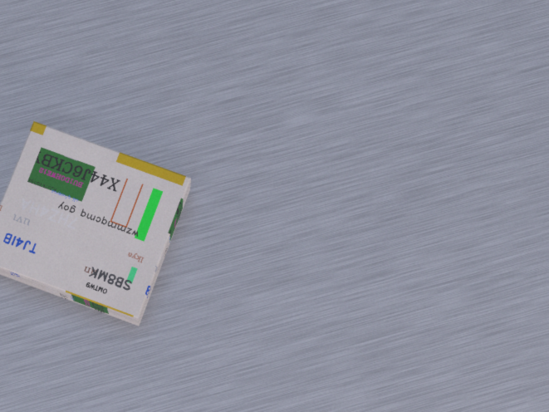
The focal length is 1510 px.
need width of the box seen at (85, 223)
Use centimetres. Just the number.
9
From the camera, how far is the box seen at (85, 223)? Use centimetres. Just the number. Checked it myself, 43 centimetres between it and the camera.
43
